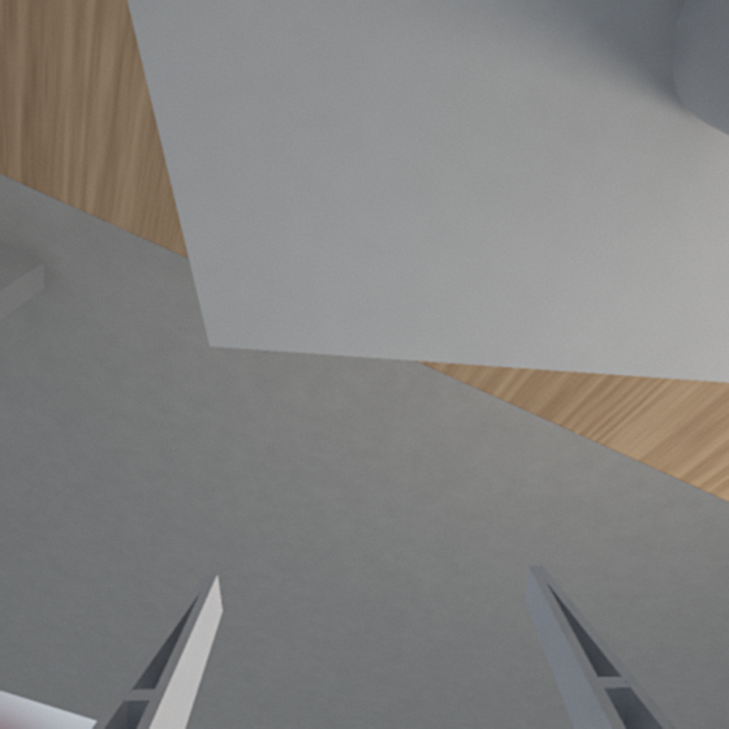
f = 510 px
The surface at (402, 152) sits 22 cm from the camera.
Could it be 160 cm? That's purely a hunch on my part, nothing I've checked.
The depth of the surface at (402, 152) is 22 cm.
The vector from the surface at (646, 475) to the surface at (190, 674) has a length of 158 cm.
